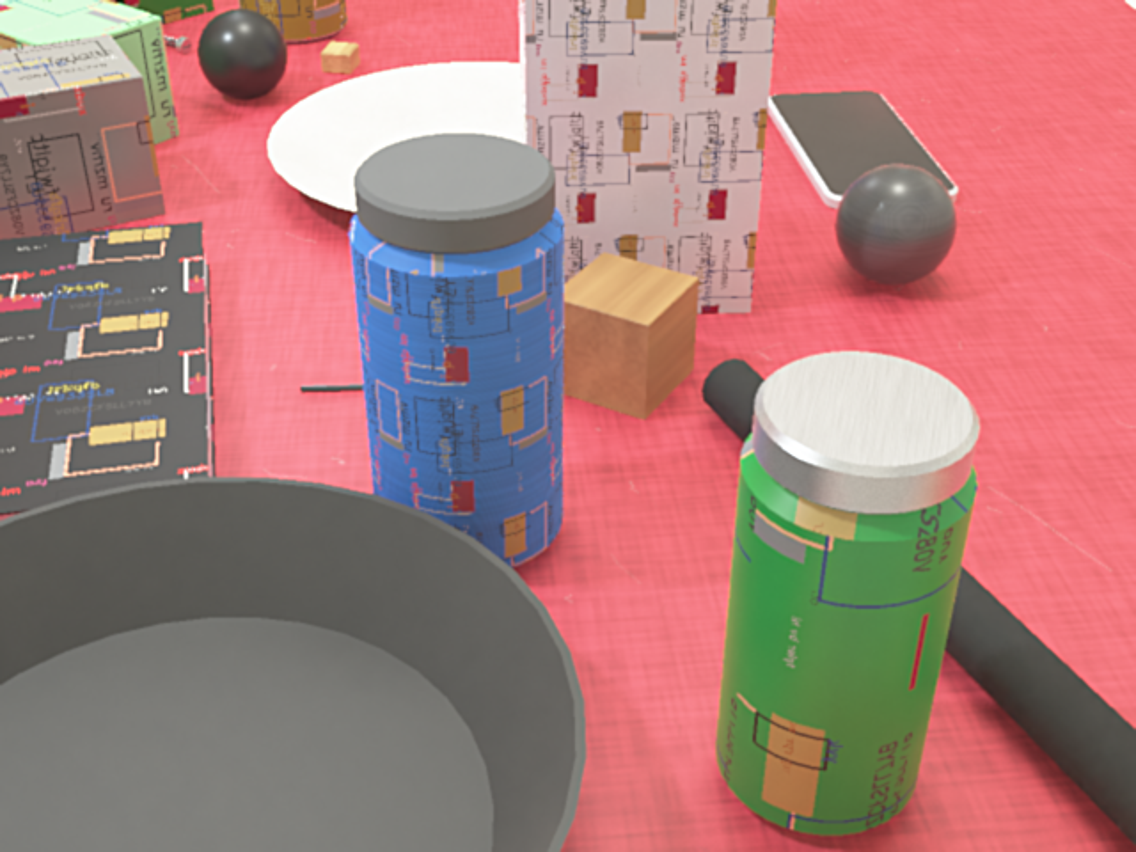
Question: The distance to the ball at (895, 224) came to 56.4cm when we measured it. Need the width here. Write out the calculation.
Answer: Distance ≈ 56.4 cm (given)
Opposite edges: (835, 225), (955, 225)
Size in pixels = 955 - 835 = 120 px
Focal length ≈ 1430 px
Real size = distance · size in pixels / focal length = 56.4 · 120 / 1430 = 4.7 cm
